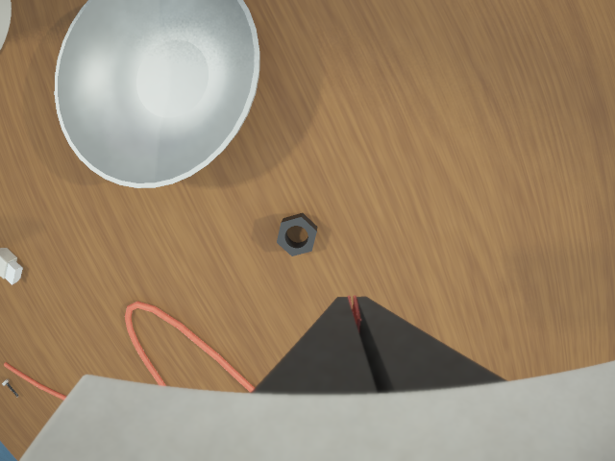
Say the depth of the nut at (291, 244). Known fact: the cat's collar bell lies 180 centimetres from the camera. Roughly 26.6 centimetres.
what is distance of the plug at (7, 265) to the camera Roughly 28 centimetres.
